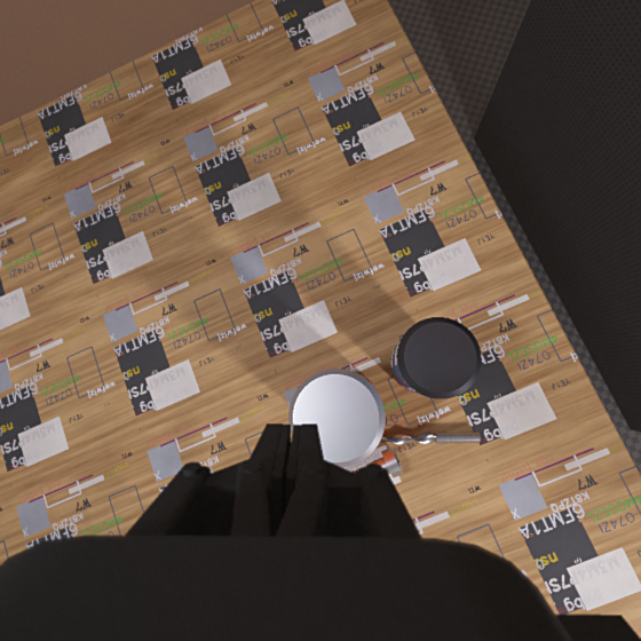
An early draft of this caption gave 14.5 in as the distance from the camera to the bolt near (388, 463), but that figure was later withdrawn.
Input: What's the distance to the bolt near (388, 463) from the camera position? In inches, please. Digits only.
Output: 14.4
